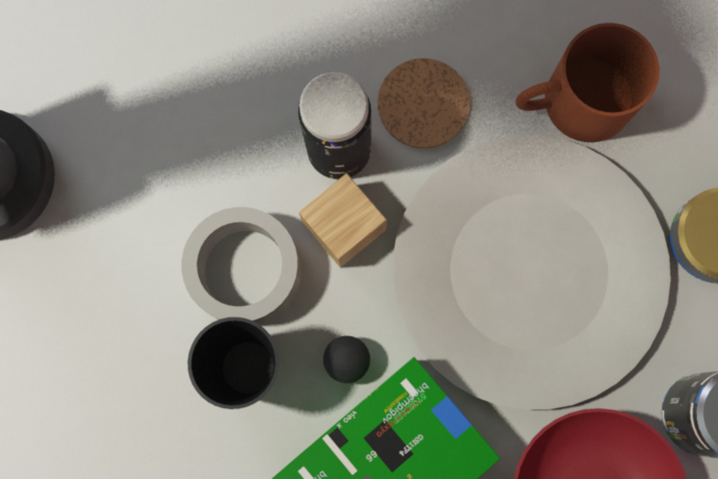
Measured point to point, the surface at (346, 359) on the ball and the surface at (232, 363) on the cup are 11.2cm apart.
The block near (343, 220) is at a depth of 90.9cm.
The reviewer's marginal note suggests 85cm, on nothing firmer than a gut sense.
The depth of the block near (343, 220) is 90.9cm.
